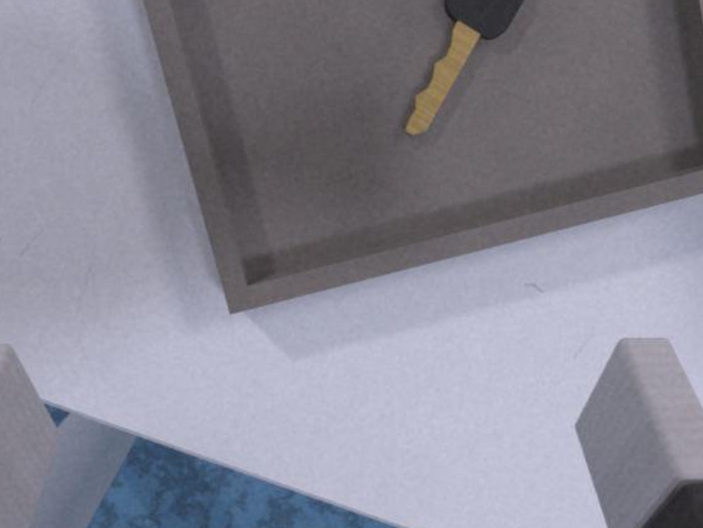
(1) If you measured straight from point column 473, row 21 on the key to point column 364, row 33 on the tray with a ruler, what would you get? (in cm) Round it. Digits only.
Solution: 3
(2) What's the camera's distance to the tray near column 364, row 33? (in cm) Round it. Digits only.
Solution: 17
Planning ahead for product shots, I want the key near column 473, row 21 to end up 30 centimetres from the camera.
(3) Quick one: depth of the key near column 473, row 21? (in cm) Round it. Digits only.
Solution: 17
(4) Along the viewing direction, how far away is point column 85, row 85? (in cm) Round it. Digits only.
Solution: 17
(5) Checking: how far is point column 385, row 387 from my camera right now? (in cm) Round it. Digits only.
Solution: 19
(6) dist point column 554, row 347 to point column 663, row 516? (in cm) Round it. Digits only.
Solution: 10
